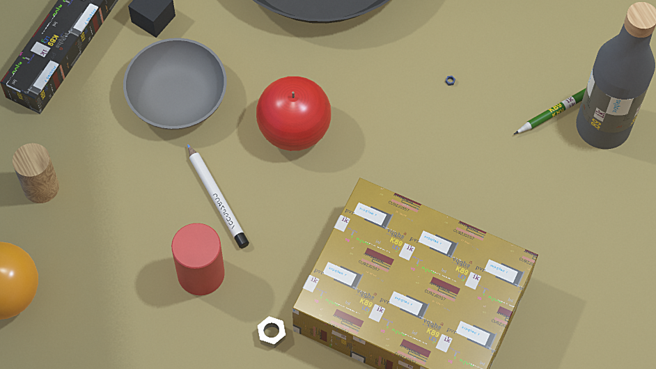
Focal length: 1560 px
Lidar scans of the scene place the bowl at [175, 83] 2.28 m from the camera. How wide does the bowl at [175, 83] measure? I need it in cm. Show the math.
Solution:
Distance = 228.0 cm (your figure)
Edge pixels: (140, 118), (210, 48)
Size in the image = √((210 - 140)² + (118 - 48)²) = 99 px
Physical size = distance × size in the image / focal length = 228.0 × 99 / 1560 = 14.5 cm
